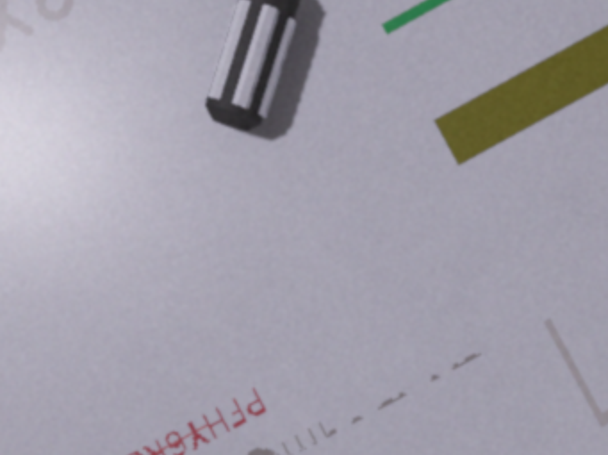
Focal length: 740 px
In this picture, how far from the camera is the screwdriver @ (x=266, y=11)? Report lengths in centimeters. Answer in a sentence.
In camera coordinates, the screwdriver @ (x=266, y=11) has a depth of 19.3 cm.
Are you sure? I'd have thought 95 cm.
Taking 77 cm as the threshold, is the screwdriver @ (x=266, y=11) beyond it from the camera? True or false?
false
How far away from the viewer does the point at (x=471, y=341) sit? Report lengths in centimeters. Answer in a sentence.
In camera coordinates, the point at (x=471, y=341) has a depth of 20.1 cm.
